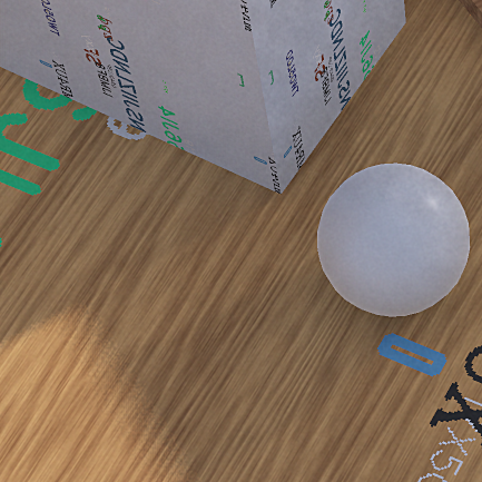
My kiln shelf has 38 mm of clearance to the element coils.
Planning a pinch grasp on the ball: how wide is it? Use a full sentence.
The width across the ball works out to 39 mm.
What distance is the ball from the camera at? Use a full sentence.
The depth at the ball is 536 mm.
